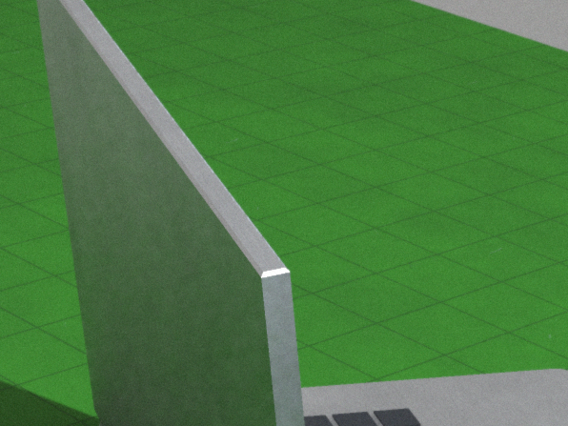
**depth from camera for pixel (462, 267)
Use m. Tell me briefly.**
Depth: 1.173 meters.

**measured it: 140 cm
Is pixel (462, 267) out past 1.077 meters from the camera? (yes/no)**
yes

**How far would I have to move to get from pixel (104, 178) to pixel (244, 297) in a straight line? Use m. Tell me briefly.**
It comes to 0.246 meters.

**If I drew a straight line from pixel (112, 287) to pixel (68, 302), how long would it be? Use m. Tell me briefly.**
0.297 meters

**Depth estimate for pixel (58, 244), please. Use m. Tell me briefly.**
It's 1.396 meters away.

